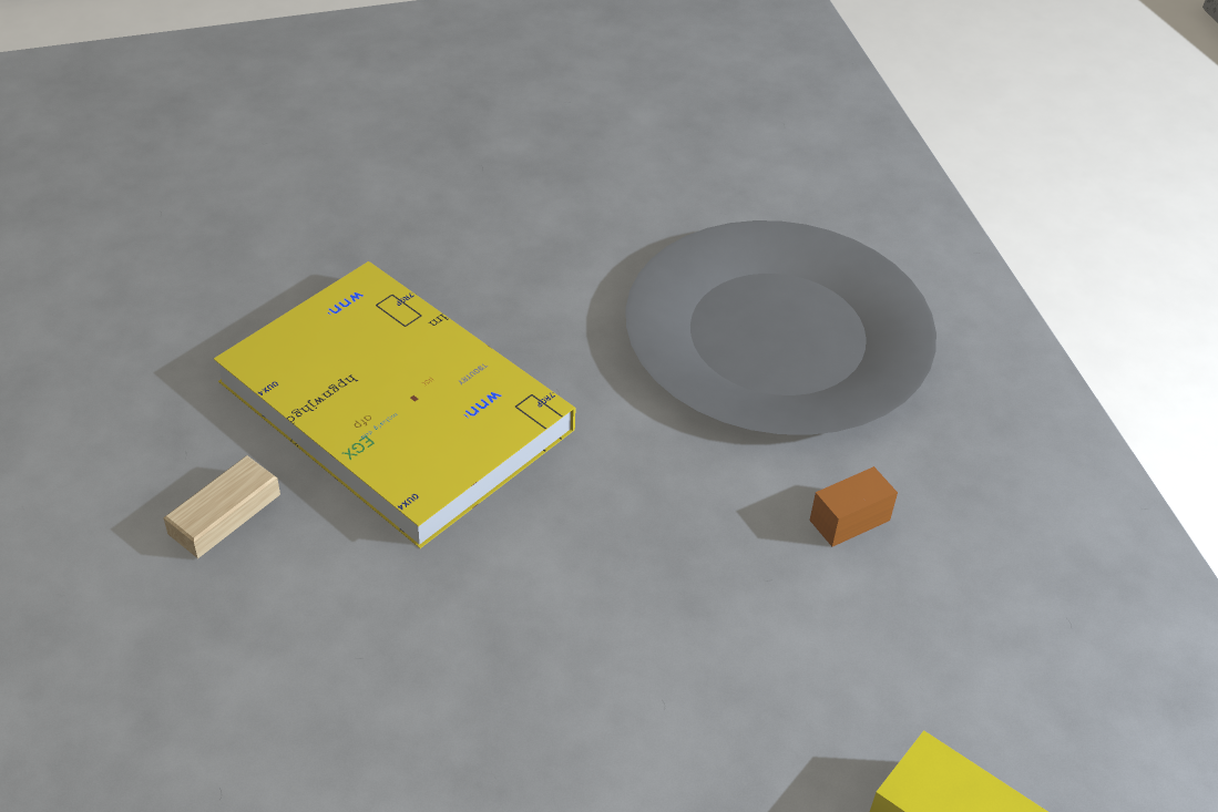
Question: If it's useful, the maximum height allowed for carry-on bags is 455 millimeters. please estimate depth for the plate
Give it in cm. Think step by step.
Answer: Real span ≈ 20.7 cm
Edges: (626, 307), (936, 348)
Span in the image = √((936 − 626)² + (348 − 307)²) = 313 px
Focal length ≈ 1530 px
Depth = focal length × real span / span in the image = 1530 × 20.7 / 313 = 101.2 cm
